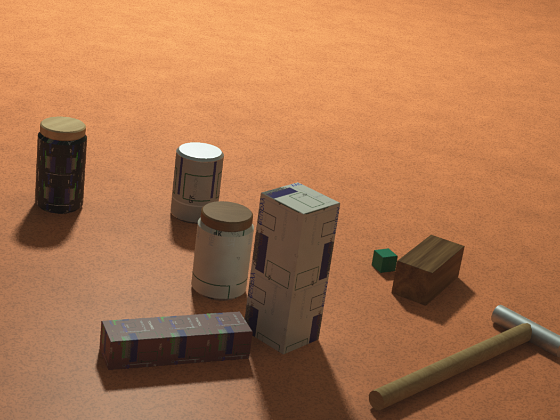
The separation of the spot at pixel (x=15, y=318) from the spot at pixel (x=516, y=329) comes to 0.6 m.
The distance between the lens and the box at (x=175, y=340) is 1.3 m.
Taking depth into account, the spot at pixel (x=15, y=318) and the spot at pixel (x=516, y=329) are 0.6 m apart.
